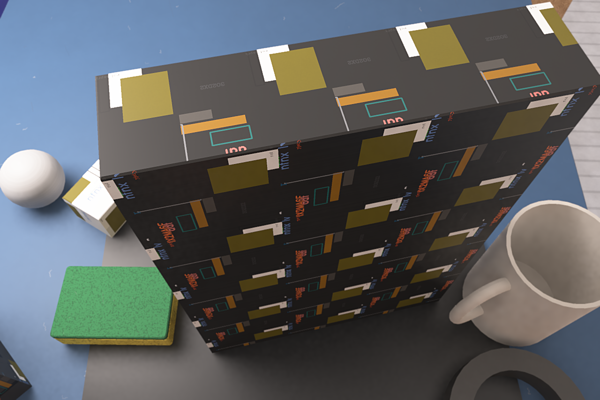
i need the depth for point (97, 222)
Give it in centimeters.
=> 47cm.
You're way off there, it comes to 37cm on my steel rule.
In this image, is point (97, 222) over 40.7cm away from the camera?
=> No.
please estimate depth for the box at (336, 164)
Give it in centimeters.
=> 17.1cm.
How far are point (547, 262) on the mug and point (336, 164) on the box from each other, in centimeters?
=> 25.3cm.
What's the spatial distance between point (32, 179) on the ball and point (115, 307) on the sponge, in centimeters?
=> 11.5cm.
